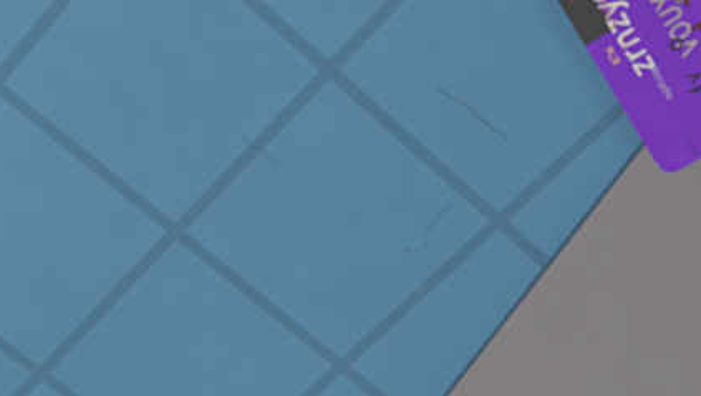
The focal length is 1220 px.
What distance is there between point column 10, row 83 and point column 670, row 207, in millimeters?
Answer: approx. 135 mm
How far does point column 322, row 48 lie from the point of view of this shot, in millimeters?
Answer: approx. 240 mm
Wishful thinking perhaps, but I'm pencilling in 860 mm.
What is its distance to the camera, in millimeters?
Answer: approx. 240 mm
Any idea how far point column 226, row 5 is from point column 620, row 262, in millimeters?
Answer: approx. 96 mm
